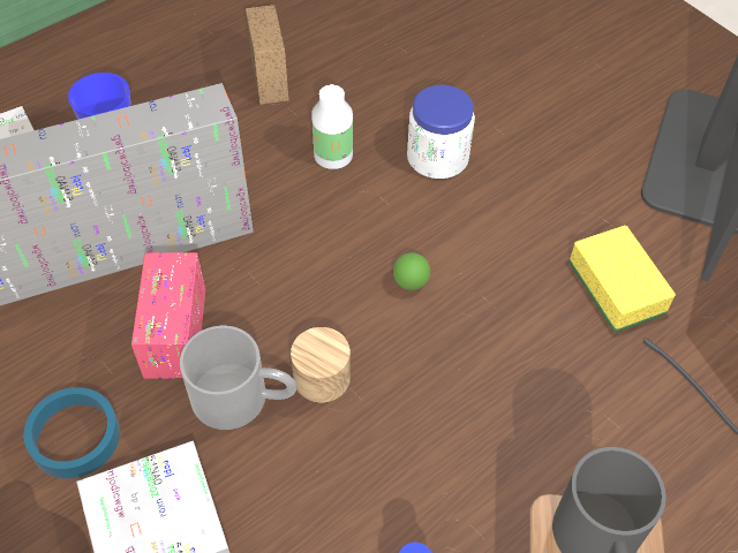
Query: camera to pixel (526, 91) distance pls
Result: 130 cm
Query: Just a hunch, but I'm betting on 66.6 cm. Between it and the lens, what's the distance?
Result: 130 cm
